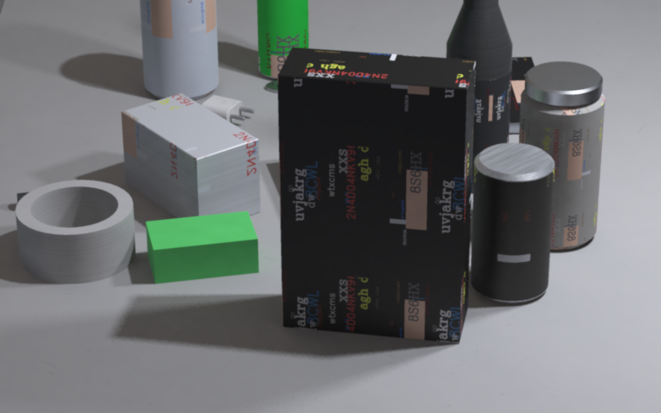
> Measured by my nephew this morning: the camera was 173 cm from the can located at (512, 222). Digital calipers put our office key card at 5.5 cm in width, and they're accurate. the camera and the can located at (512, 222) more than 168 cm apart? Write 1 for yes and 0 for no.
1
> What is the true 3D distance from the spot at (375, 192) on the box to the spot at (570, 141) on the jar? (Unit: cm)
I get 23 cm.
